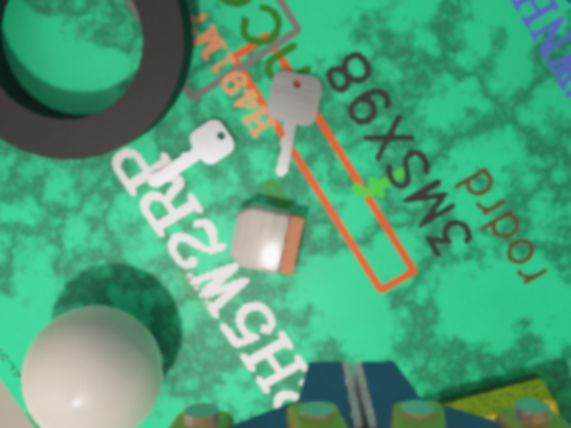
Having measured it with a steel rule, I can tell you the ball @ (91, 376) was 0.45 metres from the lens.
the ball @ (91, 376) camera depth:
0.45 metres
